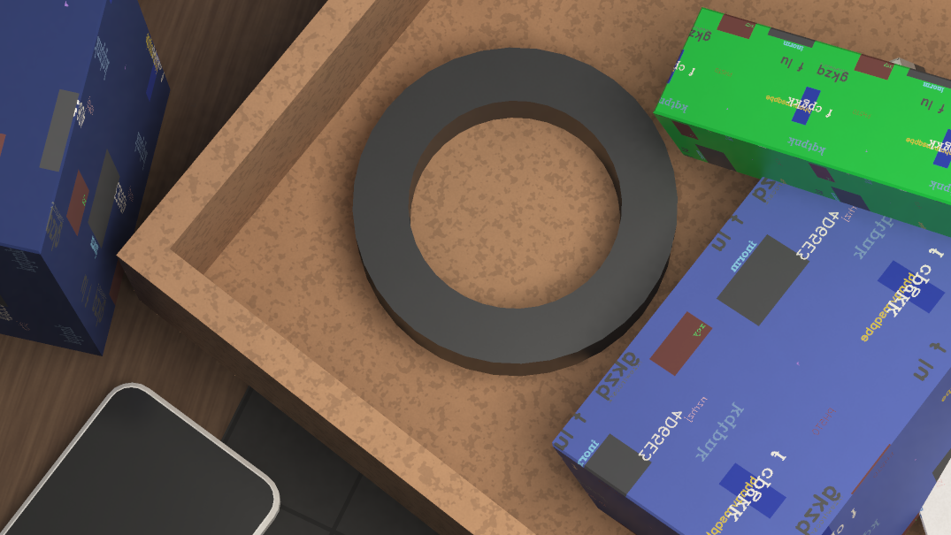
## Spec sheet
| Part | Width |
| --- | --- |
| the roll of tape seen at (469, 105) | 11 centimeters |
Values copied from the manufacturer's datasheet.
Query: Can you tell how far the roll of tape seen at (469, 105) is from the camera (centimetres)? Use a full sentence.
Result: The roll of tape seen at (469, 105) is at a depth of 122 centimeters.
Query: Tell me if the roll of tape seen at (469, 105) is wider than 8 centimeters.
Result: Yes
